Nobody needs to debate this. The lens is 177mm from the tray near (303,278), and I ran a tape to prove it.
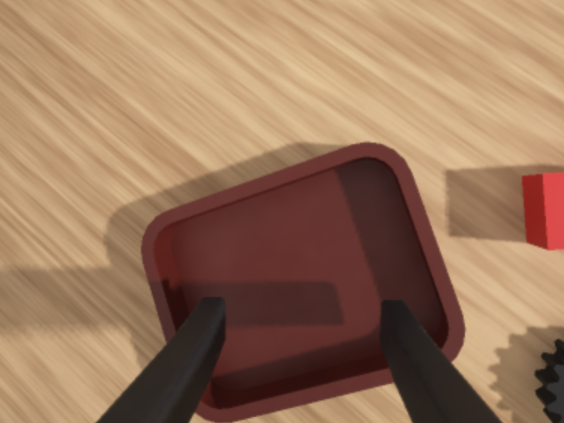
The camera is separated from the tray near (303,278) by 177mm.
